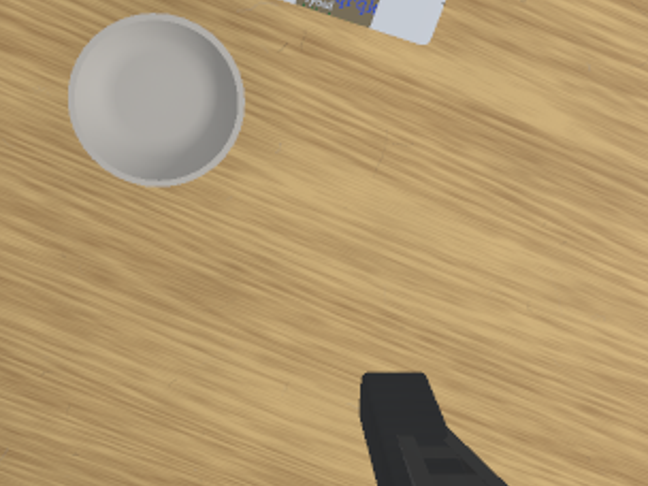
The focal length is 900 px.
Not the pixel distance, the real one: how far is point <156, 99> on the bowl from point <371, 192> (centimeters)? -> 11.2 cm
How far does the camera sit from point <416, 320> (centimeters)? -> 46.3 cm
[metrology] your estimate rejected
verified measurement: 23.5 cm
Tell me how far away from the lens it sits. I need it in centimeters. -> 23.5 cm
